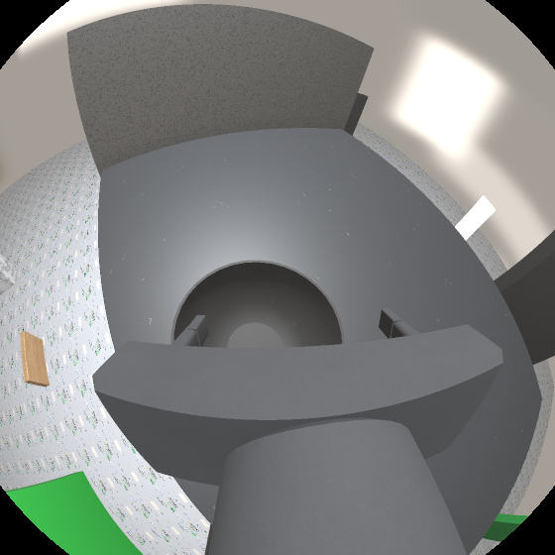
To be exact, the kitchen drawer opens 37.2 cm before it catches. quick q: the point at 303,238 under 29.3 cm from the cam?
No.
